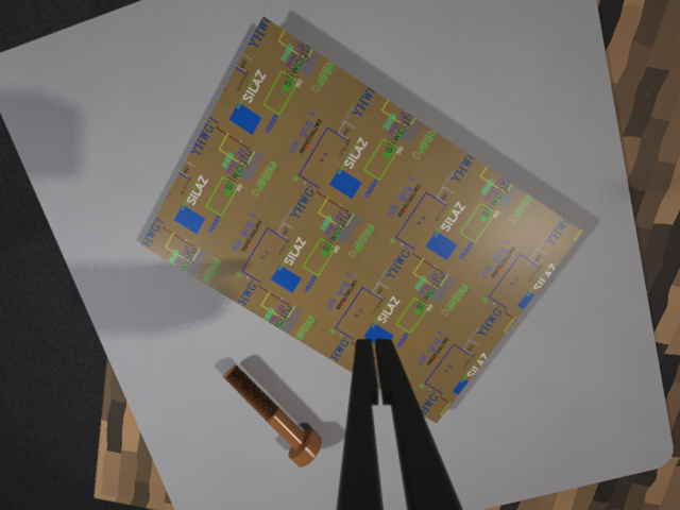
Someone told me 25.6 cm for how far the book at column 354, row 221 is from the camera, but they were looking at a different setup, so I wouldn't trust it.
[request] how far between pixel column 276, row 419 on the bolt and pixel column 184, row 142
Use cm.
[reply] 18.4 cm
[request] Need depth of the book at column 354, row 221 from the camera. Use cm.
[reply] 20.2 cm
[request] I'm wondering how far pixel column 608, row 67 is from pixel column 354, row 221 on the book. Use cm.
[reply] 17.4 cm
